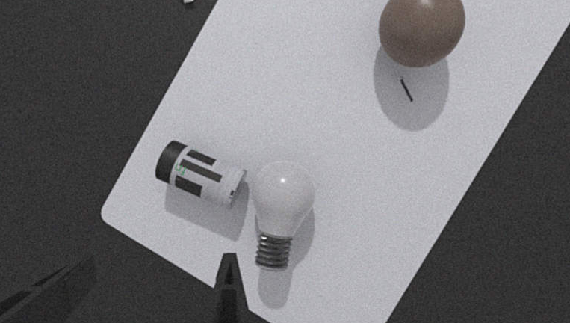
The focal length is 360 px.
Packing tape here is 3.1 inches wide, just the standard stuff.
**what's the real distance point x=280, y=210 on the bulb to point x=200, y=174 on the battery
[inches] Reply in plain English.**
Just about 2.5 inches.

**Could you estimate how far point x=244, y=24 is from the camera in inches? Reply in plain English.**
That's 11.4 inches.

